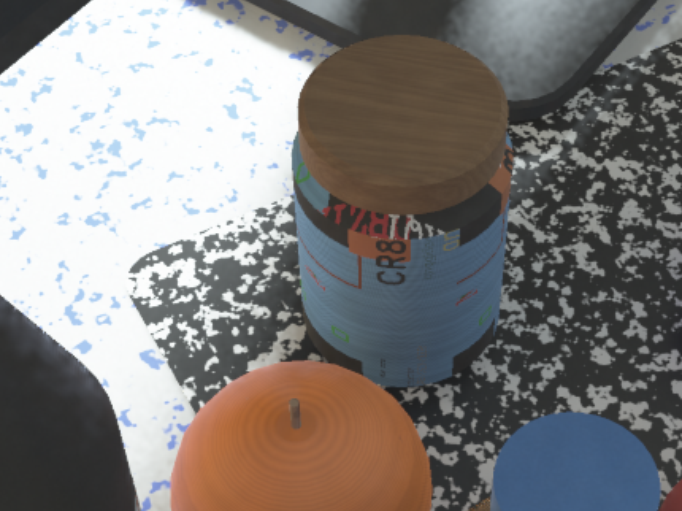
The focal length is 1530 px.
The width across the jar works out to 0.06 meters.
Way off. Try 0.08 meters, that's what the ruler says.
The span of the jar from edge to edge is 0.08 meters.
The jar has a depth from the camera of 0.54 meters.
